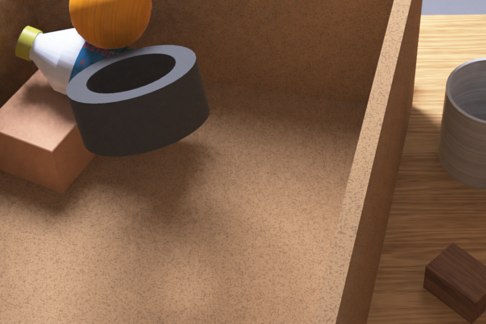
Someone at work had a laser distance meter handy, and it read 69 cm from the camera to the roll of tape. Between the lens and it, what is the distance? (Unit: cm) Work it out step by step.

Distance = 69.0 cm (as stated)
So the depth is 69.0 cm.
